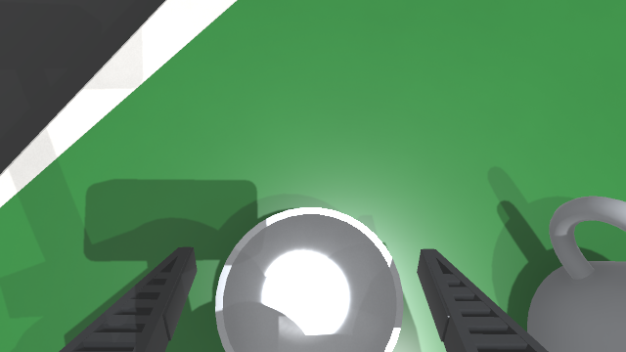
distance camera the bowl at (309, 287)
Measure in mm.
186 mm.
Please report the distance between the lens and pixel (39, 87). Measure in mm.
667 mm.
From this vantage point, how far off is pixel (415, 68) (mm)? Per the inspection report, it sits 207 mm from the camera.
207 mm.
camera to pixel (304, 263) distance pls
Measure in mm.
177 mm.
